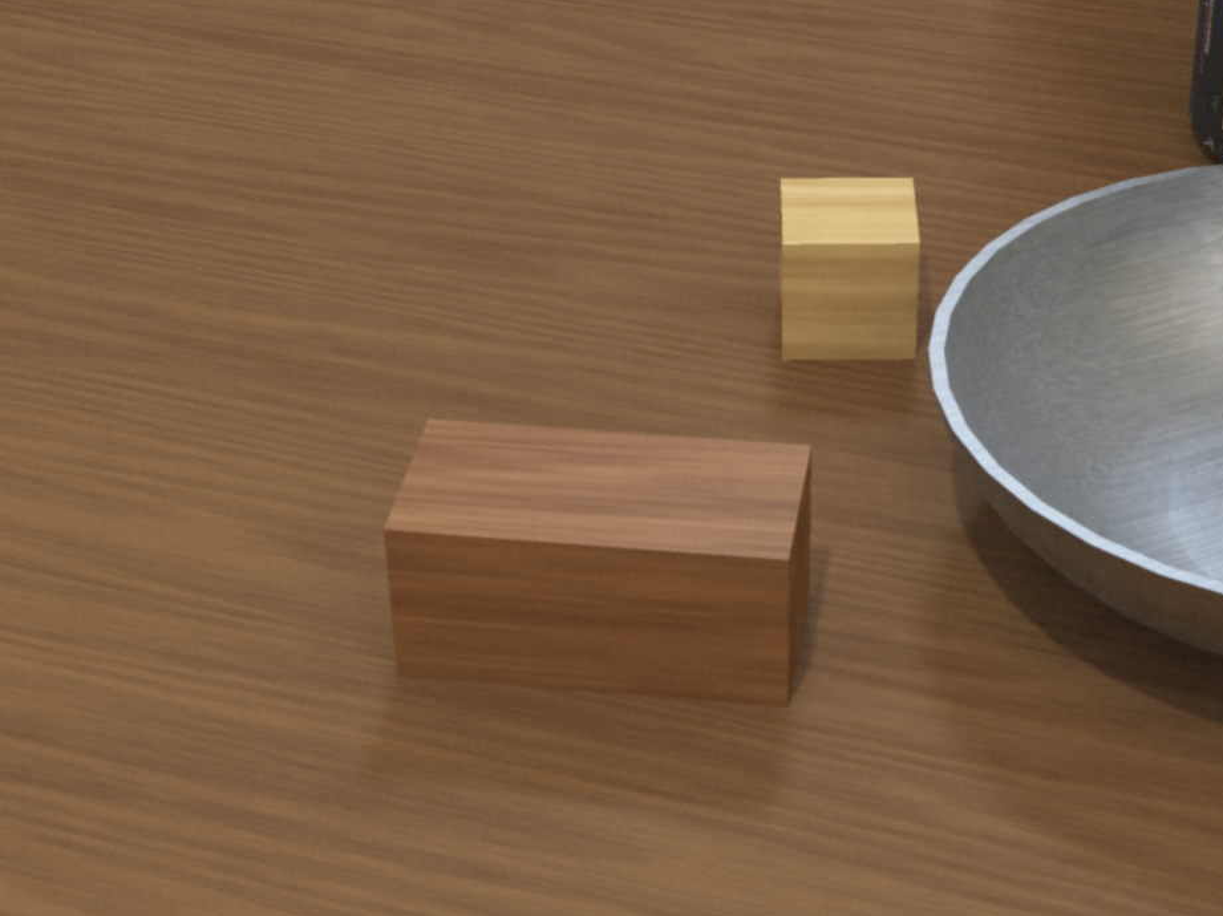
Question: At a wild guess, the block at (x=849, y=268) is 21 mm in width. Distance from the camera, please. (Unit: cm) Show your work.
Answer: Actual span: about 3.1 cm
Opposite edges: (781, 268), (918, 268)
Apparent span = 918 - 781 = 137 px
Focal length: about 2850 px
Distance from the camera = focal length * actual span / apparent span = 2850 * 3.1 / 137 = 64.5 cm
